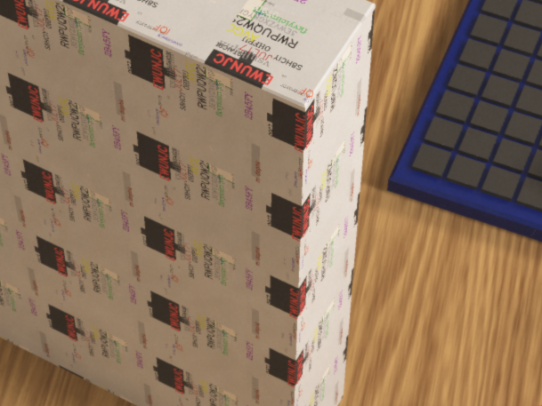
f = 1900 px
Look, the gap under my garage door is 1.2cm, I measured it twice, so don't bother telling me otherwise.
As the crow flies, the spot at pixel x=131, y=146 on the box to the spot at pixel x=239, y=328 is 11.2cm.
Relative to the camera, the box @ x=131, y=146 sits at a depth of 73.9cm.
